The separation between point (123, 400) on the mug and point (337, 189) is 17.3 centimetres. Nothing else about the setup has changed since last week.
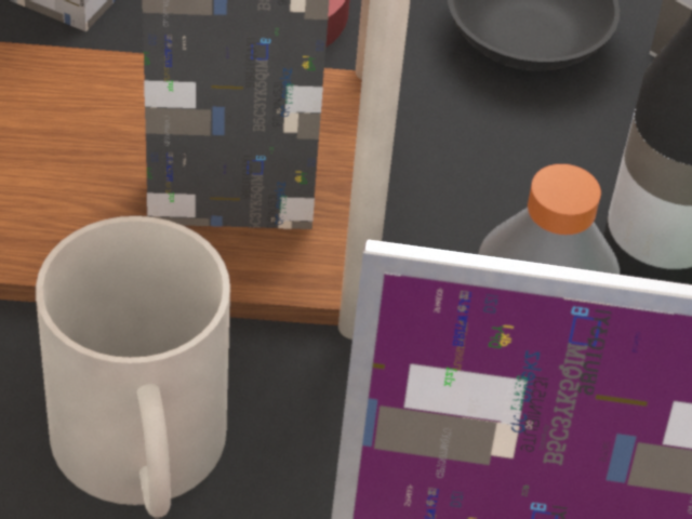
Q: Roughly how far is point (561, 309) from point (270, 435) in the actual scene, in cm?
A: 18.1 centimetres
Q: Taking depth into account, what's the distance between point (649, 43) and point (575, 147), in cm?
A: It comes to 7.9 centimetres.
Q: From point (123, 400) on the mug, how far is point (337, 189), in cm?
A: No need to estimate: it's 17.3 centimetres.
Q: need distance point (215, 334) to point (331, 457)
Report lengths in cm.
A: I get 8.8 centimetres.
